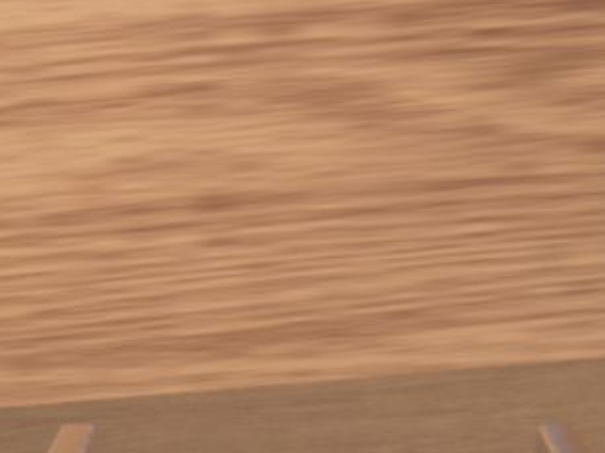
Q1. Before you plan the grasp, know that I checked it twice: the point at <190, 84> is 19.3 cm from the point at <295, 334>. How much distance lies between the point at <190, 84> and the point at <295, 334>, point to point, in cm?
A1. 19.3

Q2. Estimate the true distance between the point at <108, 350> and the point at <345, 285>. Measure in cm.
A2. 17.5

